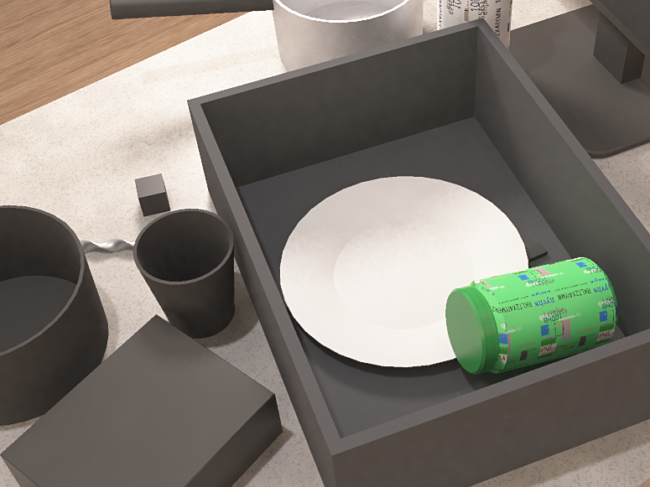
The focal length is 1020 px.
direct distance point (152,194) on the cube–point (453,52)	326 millimeters
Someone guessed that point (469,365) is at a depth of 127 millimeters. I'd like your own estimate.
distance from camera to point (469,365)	825 millimeters
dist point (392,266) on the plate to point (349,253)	44 millimeters
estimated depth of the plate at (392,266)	947 millimeters
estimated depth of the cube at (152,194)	1005 millimeters
